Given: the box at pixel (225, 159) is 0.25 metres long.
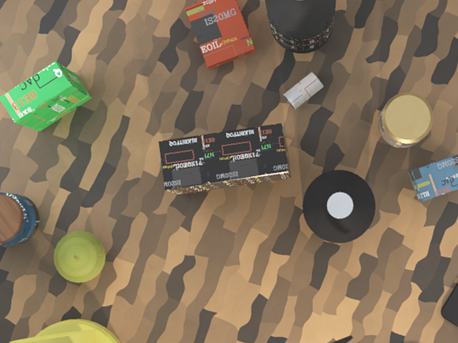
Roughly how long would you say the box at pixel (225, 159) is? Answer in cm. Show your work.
Real size ≈ 25.0 cm (as stated)
There's nothing to calculate: the length is 25.0 cm.
